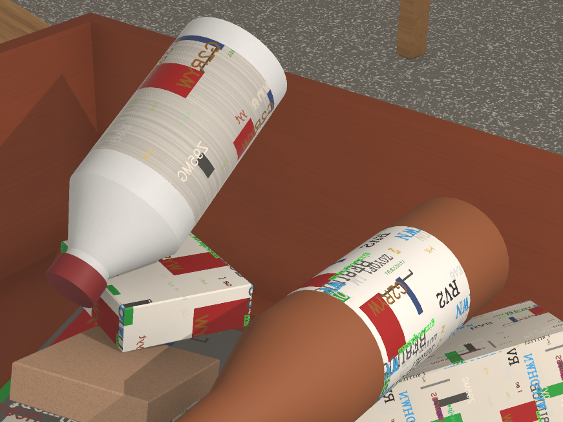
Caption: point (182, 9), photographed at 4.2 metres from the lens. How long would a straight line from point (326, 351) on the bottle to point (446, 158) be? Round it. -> 0.29 metres
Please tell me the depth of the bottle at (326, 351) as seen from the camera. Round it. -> 0.56 metres
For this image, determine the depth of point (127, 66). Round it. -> 0.99 metres
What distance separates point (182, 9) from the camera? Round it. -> 4.2 metres
